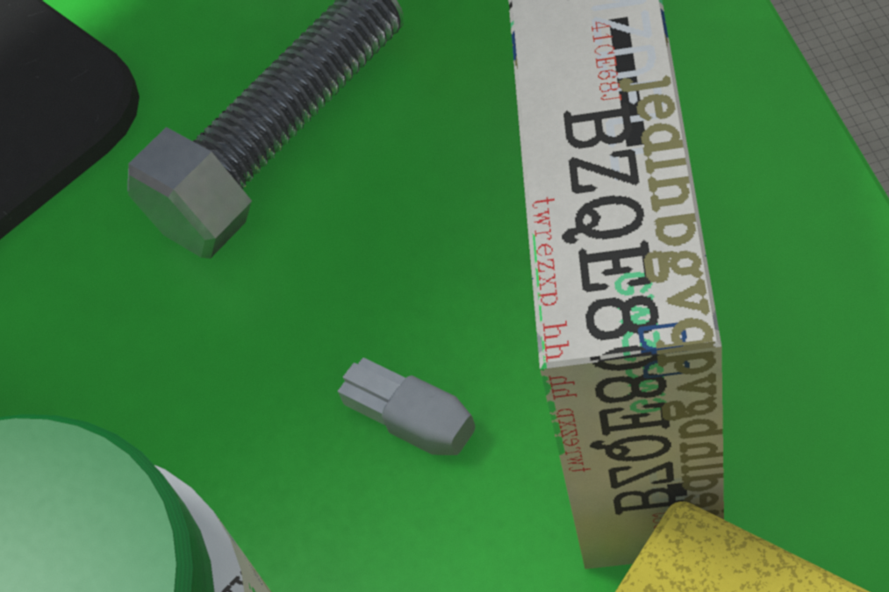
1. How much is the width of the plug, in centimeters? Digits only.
1.5
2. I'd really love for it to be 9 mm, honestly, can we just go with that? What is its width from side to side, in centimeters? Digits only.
1.5
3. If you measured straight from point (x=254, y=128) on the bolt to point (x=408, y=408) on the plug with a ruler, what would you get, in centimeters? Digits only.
10.1
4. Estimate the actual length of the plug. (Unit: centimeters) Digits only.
3.7
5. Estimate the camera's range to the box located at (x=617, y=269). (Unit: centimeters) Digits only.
25.7
